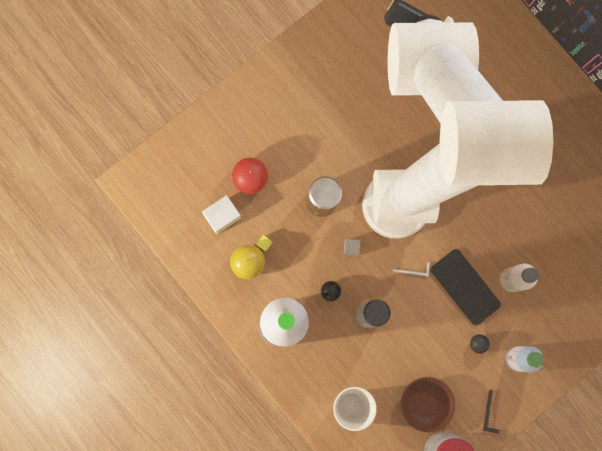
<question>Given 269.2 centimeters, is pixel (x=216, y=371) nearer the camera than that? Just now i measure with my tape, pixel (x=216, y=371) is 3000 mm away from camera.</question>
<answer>No.</answer>
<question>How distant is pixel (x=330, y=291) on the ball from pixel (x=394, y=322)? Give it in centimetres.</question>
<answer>~16.8 centimeters.</answer>
